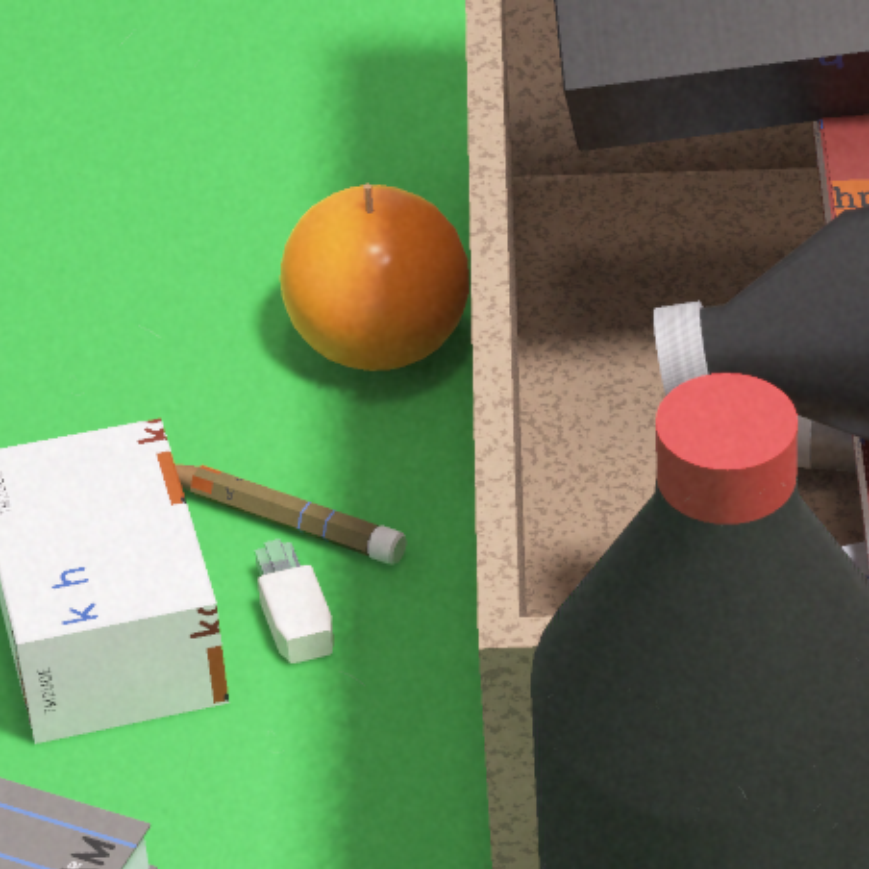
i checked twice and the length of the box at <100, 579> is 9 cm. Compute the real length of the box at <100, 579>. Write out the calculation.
Actual size ~ 9.0 cm (given)
There's nothing to calculate: the length is 9.0 cm.
